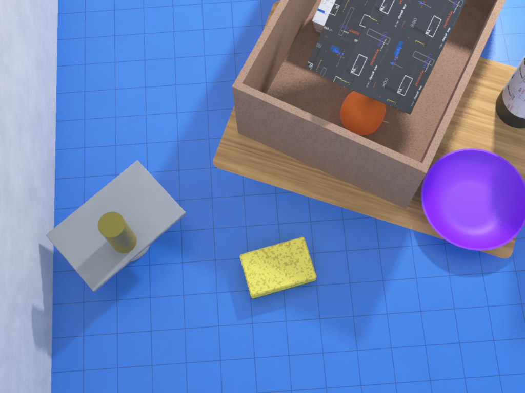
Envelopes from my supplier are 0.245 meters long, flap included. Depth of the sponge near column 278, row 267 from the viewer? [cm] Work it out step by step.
Actual size ≈ 10.3 cm
Edge pixels: (245, 277), (310, 258)
Size in the image = √((310 - 245)² + (277 - 258)²) = 68 px
Focal length ≈ 740 px
Distance from the camera = focal length × actual size / size in the image = 740 × 10.3 / 68 = 112.1 cm
